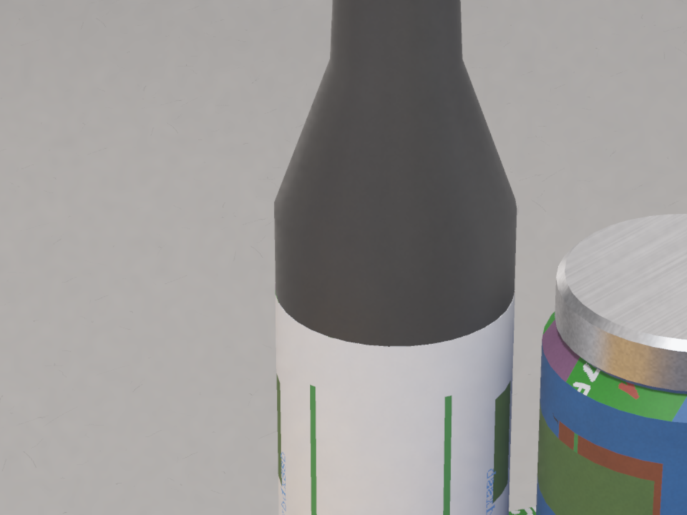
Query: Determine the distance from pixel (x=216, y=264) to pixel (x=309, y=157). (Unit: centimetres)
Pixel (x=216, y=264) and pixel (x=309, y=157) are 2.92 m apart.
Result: 292 centimetres
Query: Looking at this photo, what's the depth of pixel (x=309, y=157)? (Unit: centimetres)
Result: Around 95.6 centimetres
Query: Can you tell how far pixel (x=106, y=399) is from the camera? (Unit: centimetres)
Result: Around 355.8 centimetres
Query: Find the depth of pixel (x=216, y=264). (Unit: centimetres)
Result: Around 387.1 centimetres
